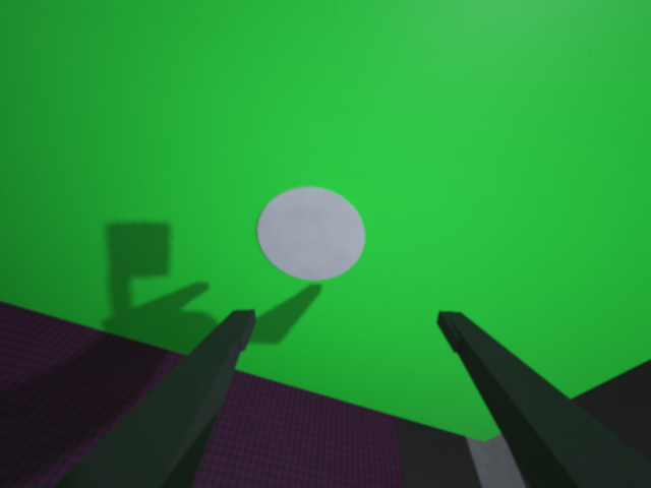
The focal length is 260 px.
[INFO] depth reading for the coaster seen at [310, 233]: 22.6 cm
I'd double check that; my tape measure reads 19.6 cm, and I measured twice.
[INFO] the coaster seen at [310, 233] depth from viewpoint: 19.6 cm
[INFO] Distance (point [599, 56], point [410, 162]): 10.1 cm
